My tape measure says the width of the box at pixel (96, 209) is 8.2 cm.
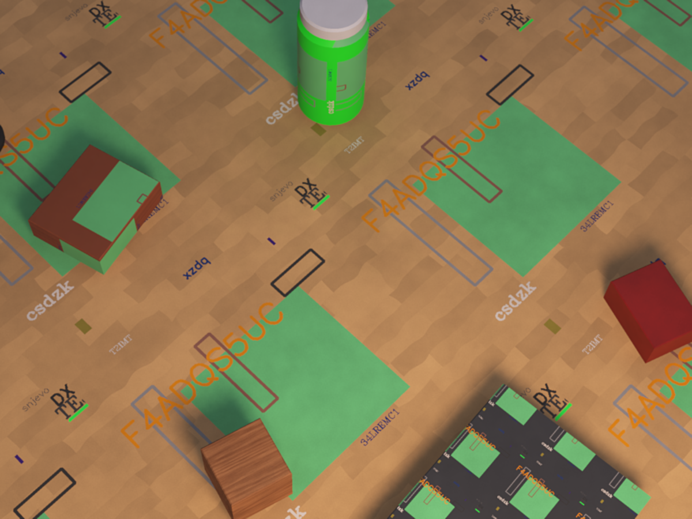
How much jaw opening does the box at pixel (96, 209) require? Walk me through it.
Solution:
Real span ≈ 8.2 cm, as given
So the width is 8.2 cm.
